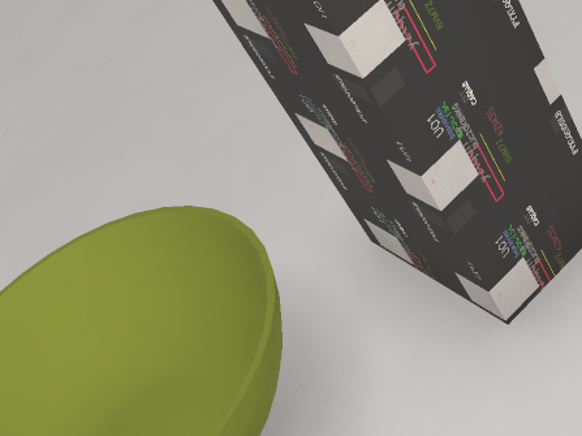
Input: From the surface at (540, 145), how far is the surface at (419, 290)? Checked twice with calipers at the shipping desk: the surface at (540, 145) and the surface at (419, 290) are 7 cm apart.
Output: 7 cm
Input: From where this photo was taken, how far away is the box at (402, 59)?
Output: 27.9 cm
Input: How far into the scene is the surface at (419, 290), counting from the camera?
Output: 36 cm
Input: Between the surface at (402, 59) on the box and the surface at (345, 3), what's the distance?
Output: 2.3 cm
